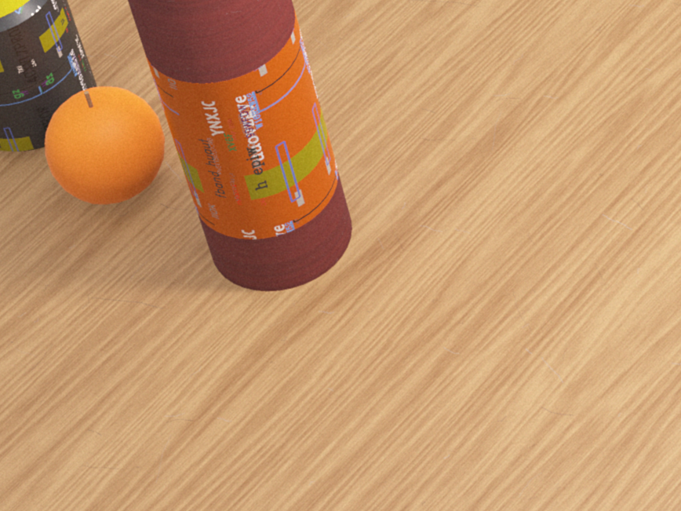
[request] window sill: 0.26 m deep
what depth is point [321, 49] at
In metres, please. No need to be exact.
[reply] about 1.5 m
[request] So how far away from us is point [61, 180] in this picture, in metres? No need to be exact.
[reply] about 1.5 m
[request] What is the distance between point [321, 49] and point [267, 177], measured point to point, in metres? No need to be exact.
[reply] about 0.2 m
